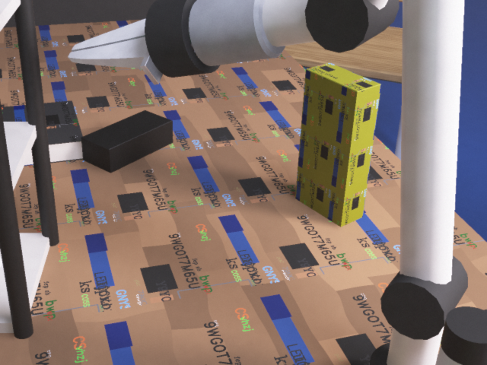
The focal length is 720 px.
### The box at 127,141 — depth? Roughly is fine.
99 cm

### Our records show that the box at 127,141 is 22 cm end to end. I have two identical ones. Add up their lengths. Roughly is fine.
44 cm

